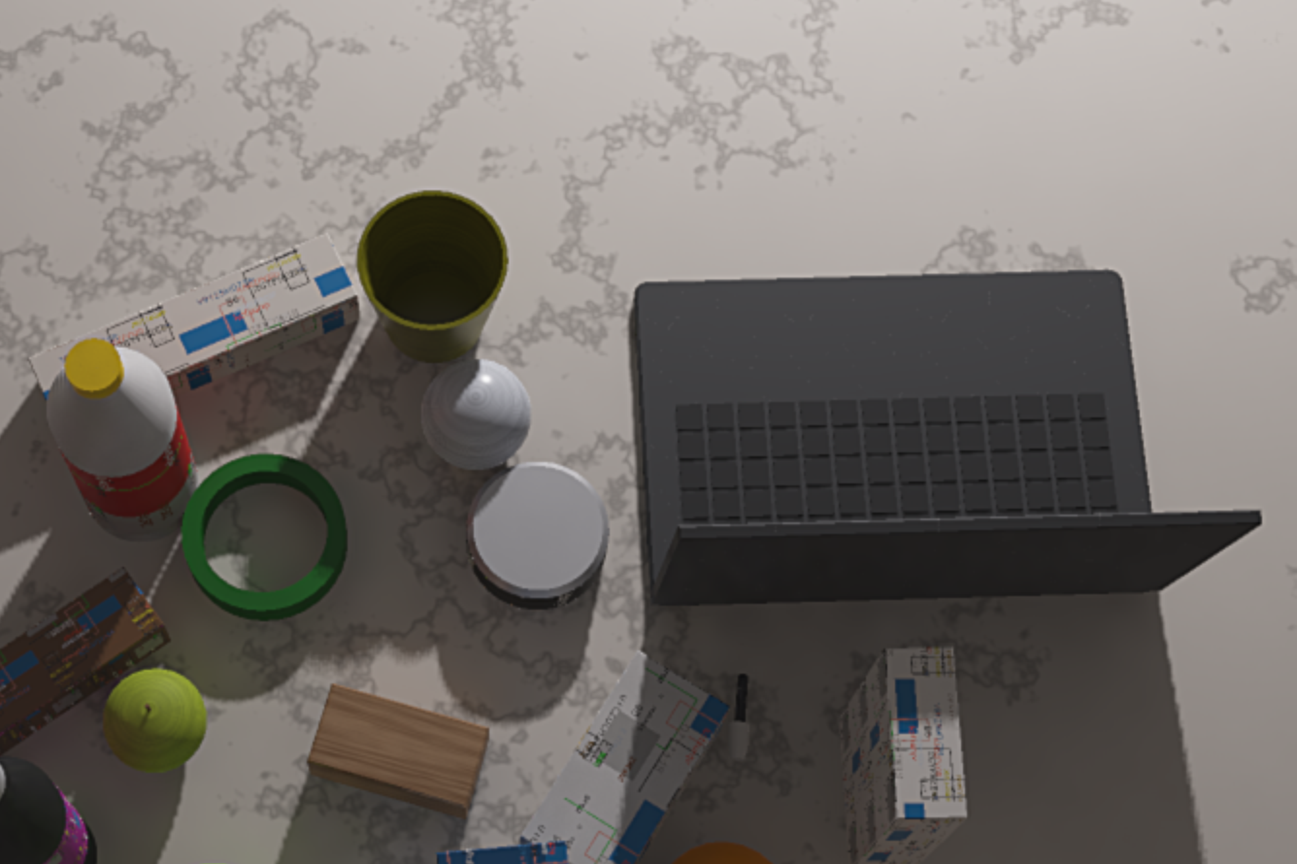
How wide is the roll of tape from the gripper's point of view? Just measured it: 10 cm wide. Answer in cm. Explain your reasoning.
Physical size = 10.0 cm (given)
No estimate is needed, so the answer is 10.0 cm.
